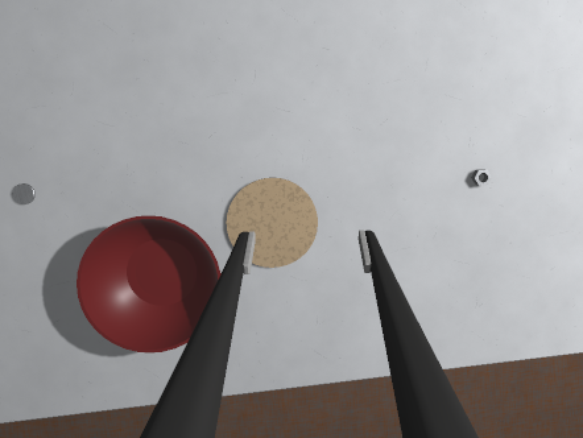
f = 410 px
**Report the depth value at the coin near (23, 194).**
16 inches

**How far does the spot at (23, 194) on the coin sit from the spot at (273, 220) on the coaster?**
10 inches

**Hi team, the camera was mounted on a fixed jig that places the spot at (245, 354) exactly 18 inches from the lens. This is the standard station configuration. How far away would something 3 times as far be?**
54 inches

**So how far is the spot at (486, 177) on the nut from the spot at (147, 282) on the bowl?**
15 inches

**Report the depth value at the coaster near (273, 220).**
17 inches

